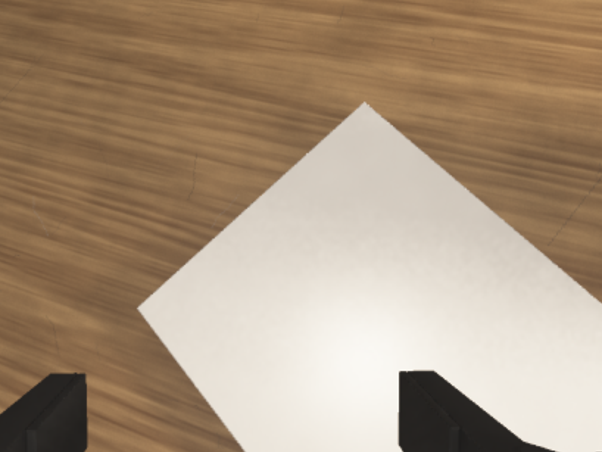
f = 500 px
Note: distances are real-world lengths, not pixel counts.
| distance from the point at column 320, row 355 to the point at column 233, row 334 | 4.5 cm |
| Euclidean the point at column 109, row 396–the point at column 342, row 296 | 14.4 cm |
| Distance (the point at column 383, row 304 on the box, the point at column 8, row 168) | 26.1 cm |
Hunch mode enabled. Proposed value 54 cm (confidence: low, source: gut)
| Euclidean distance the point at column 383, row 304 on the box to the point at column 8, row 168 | 26.1 cm |
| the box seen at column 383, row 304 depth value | 25.3 cm |
